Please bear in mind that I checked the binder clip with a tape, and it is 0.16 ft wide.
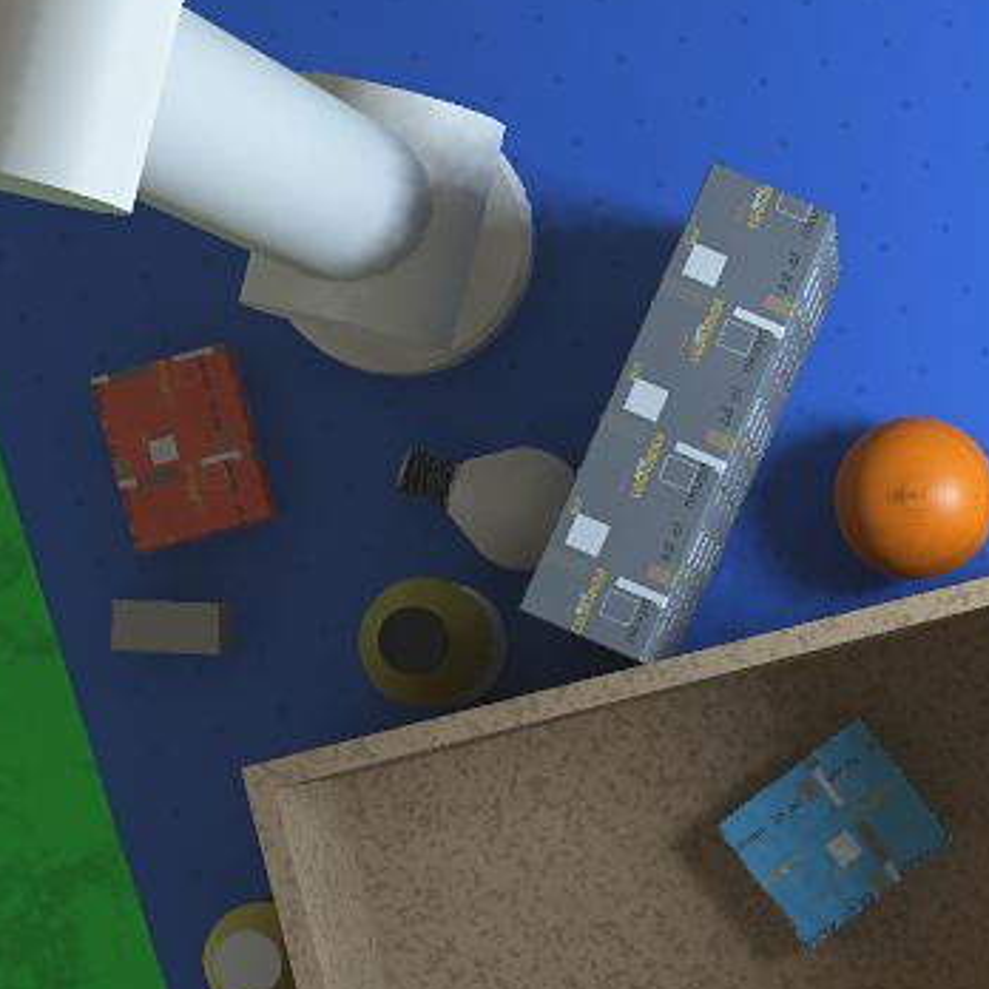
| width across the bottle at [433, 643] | 0.2 ft. |
